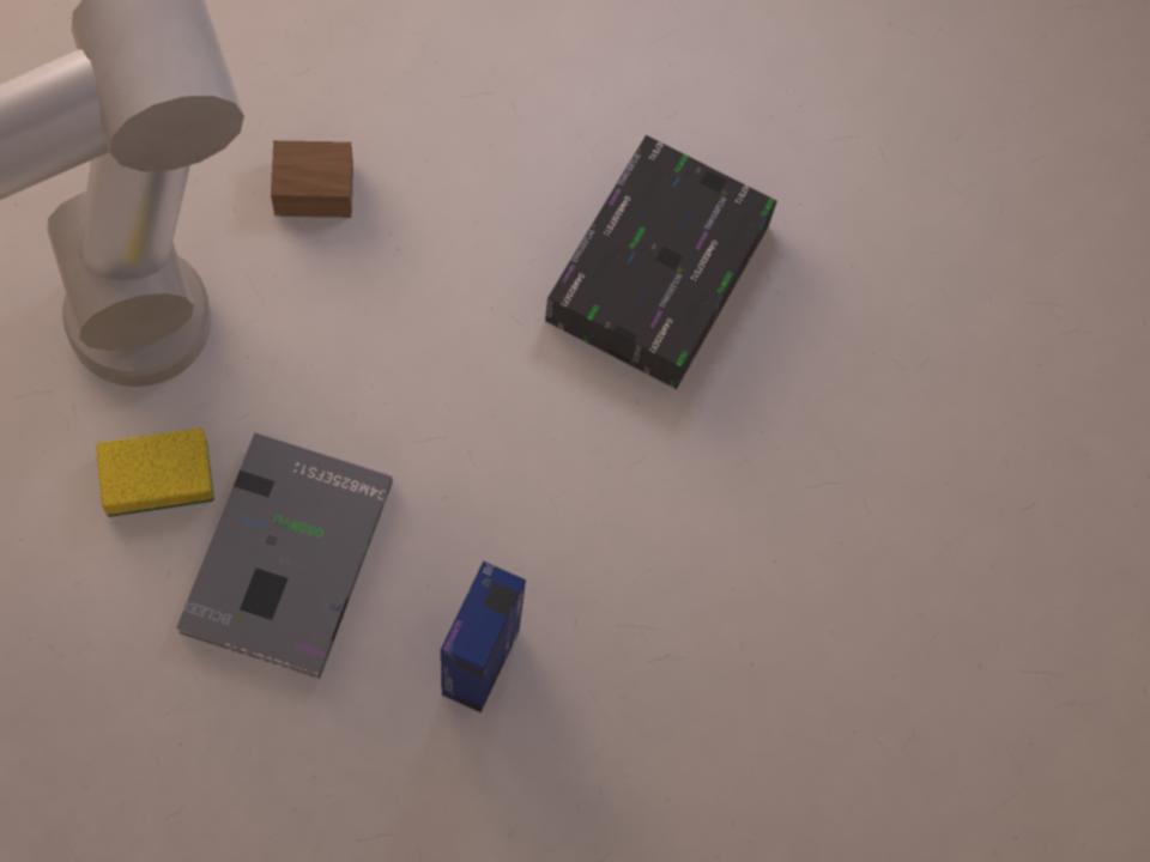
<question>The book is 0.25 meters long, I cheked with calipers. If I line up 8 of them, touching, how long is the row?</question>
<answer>2 meters</answer>
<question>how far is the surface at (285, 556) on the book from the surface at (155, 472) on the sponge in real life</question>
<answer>0.18 meters</answer>
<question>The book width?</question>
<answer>0.17 meters</answer>
